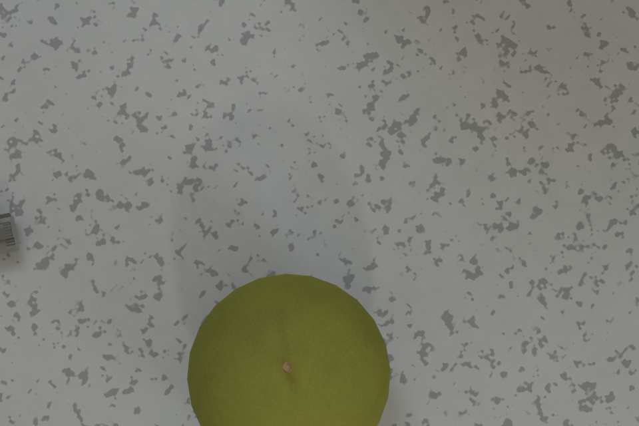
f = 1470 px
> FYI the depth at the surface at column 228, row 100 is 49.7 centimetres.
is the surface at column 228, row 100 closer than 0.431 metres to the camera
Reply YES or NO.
NO
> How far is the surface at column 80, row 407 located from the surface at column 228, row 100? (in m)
roughly 0.113 metres
